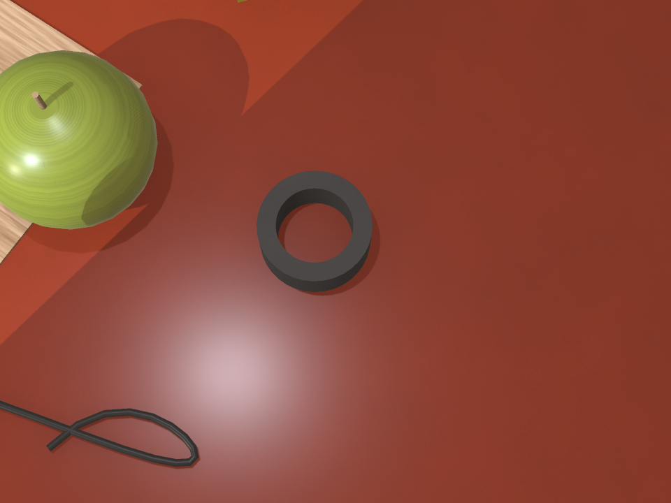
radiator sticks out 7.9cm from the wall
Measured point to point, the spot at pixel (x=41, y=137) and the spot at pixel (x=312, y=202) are 11.8cm apart.
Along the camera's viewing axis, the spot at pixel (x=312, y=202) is 41.4cm out.
